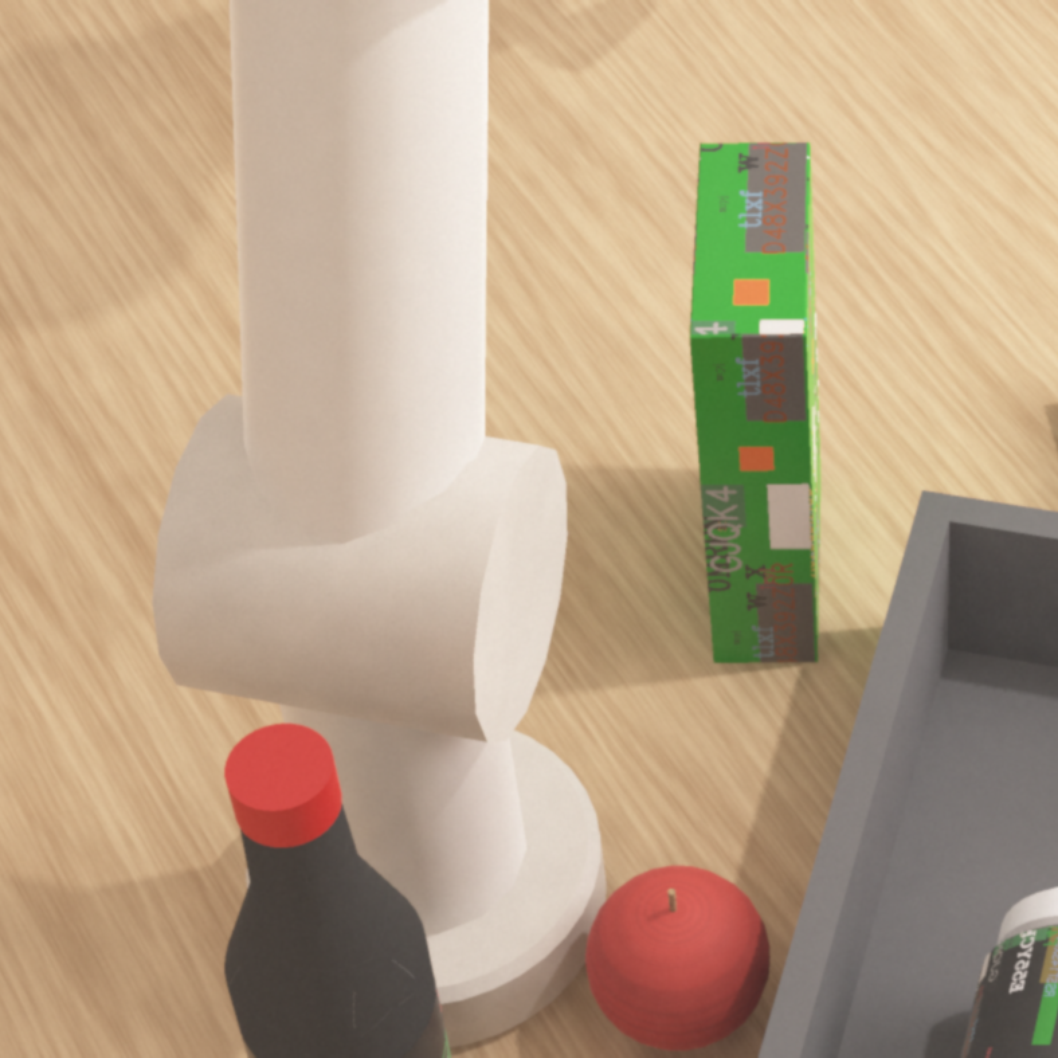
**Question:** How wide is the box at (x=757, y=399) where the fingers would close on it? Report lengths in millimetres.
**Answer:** 42 millimeters

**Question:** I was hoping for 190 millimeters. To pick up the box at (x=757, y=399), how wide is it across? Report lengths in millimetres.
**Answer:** 42 millimeters

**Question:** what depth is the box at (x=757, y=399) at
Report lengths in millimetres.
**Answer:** 1085 millimeters

